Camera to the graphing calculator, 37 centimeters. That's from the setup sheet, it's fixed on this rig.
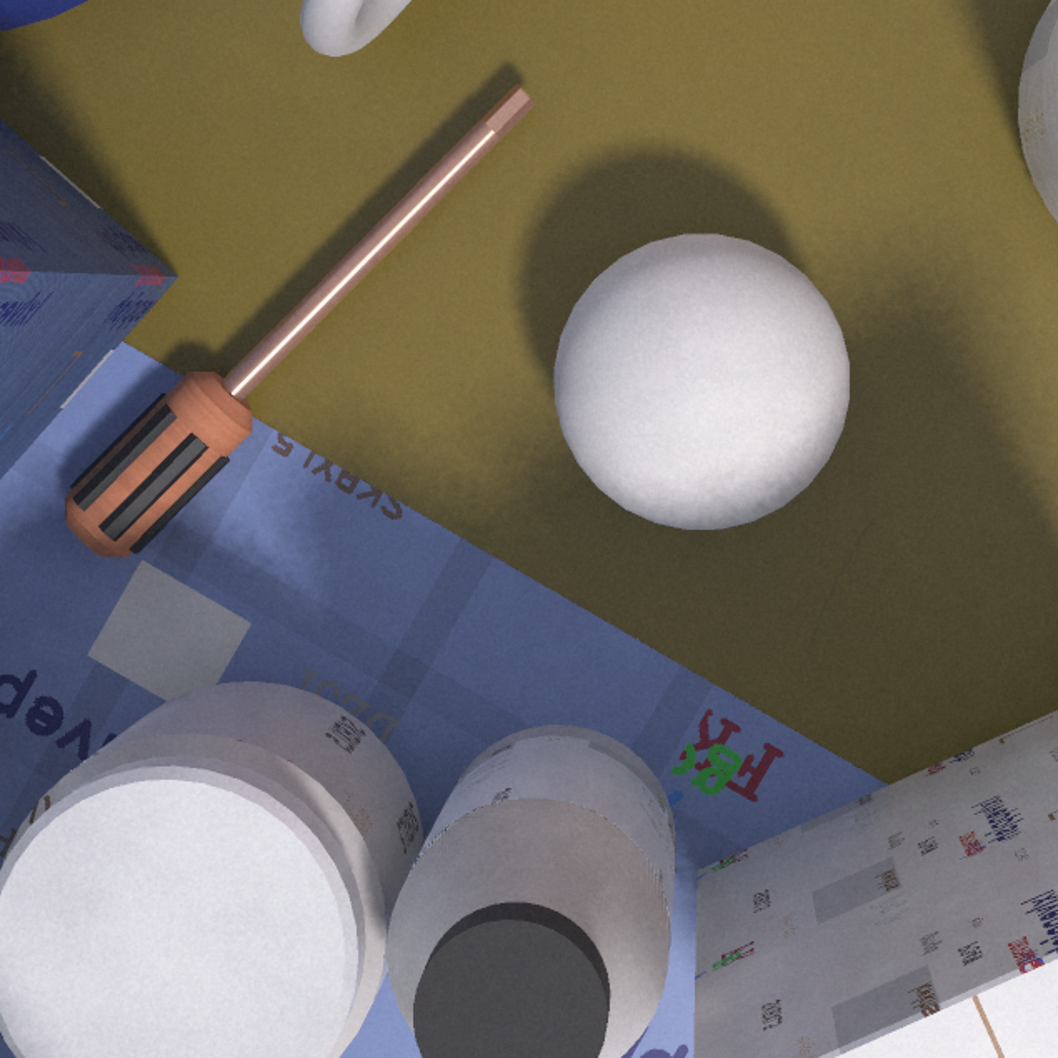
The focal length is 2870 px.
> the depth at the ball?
52.2 centimeters
